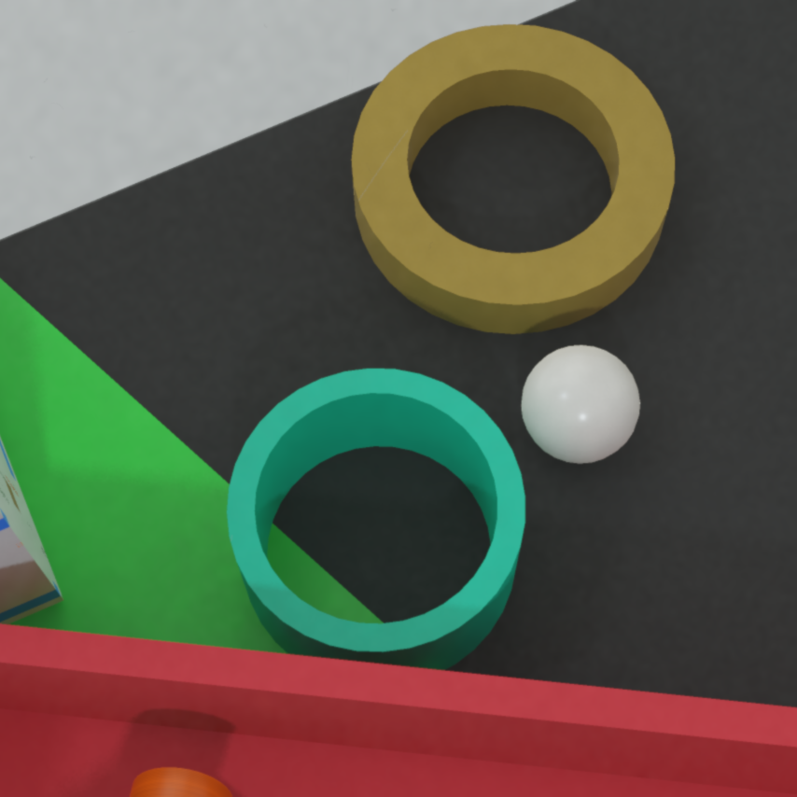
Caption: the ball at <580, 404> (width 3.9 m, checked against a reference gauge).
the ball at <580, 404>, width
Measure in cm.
That 3.9 m doesn't fit this picture. I'd estimate 3.9 centimetres.
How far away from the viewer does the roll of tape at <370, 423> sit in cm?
around 55 centimetres
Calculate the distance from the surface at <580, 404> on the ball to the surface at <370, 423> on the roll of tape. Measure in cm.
around 7.1 centimetres
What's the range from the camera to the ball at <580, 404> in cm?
around 53.5 centimetres
